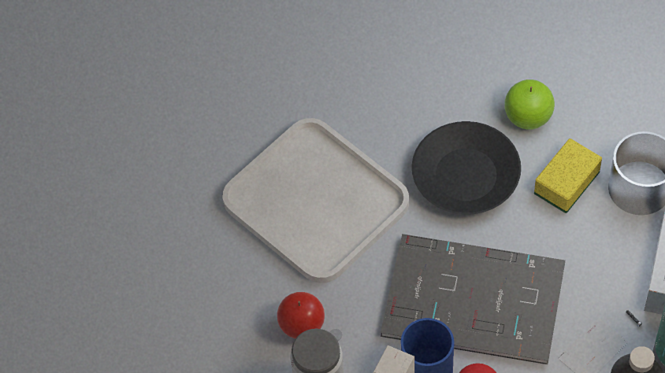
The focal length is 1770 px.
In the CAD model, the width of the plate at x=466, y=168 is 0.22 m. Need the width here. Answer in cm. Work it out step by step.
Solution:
True size ≈ 22.0 cm (from the question)
Answer: 22.0 cm
